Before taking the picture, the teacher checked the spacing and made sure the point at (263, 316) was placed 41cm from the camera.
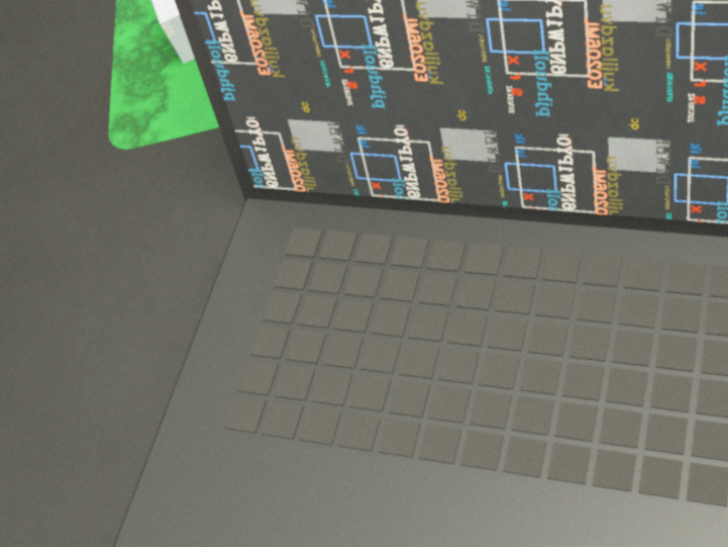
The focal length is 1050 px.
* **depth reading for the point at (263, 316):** 41cm.
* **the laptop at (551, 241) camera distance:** 39cm.
